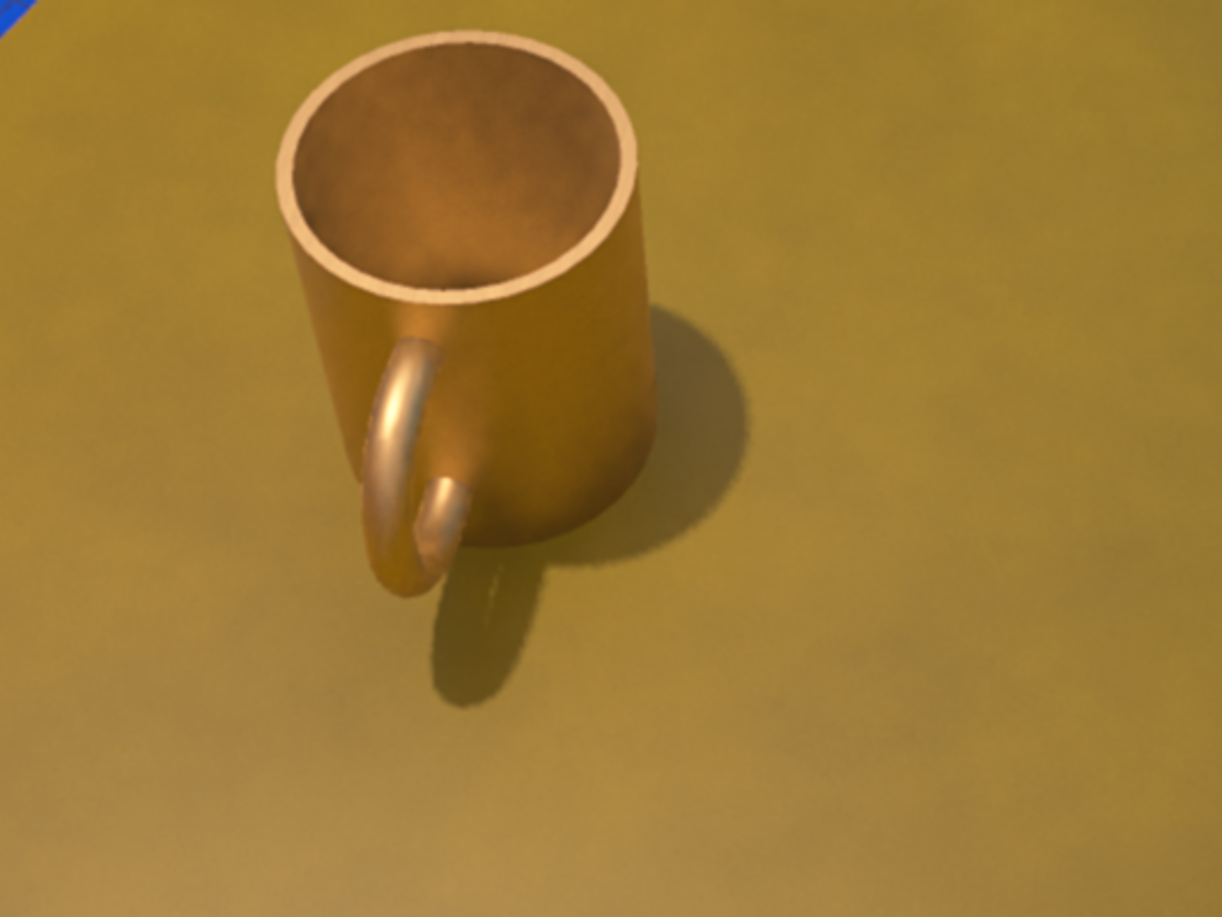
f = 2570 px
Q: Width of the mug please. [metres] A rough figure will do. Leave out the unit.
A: 0.07
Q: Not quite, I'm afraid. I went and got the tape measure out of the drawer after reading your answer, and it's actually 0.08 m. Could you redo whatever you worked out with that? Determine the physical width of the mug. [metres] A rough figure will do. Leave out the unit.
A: 0.08
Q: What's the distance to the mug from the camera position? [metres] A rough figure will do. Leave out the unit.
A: 0.6
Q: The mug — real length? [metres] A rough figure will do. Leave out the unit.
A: 0.13
